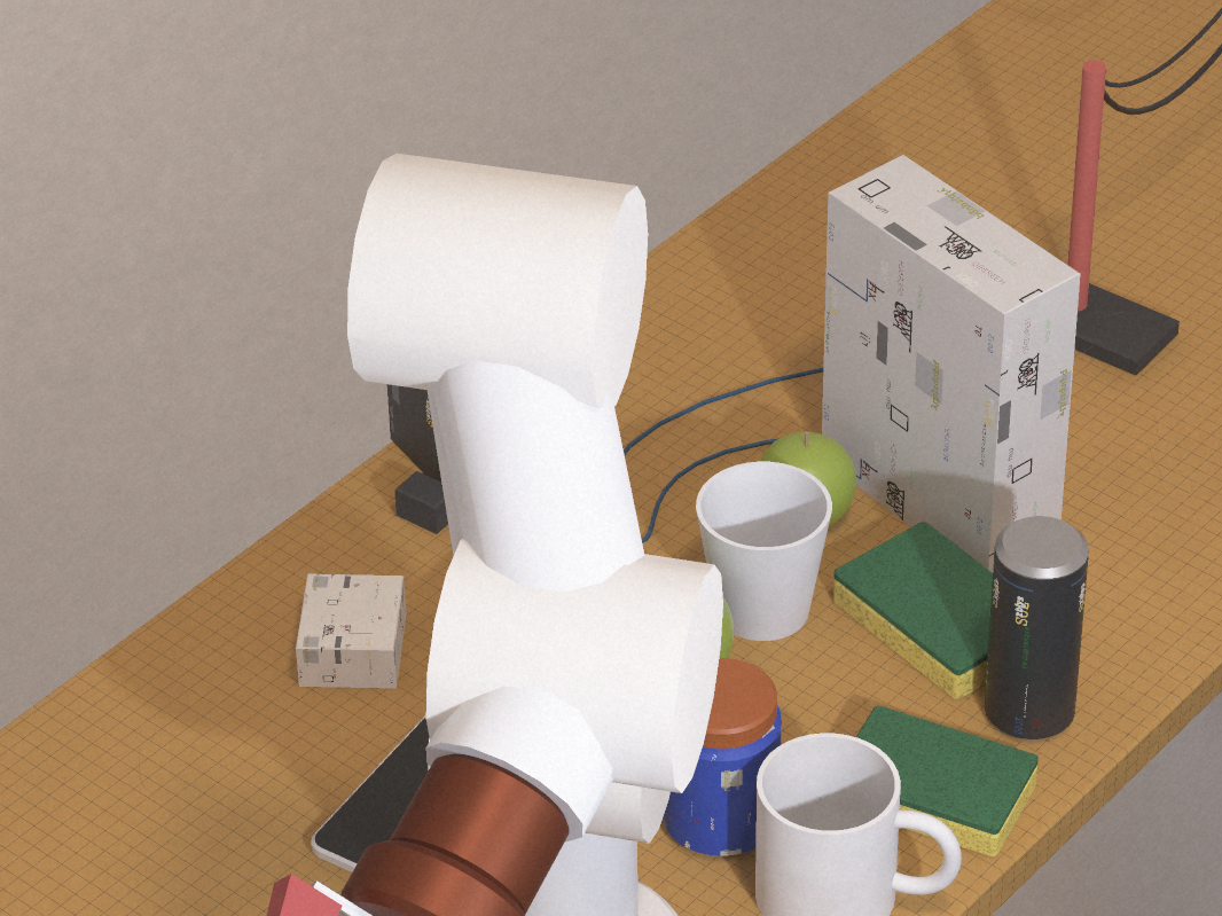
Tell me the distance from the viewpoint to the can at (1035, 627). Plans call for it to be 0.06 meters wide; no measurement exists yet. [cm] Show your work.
Real size ≈ 5.2 cm
Edge pixels: (989, 625), (1081, 631)
Size in pixels = √((1081 - 989)² + (631 - 625)²) = 92 px
Focal length ≈ 3950 px
Distance from the camera = focal length × real size / size in pixels = 3950 × 5.2 / 92 = 223.3 cm
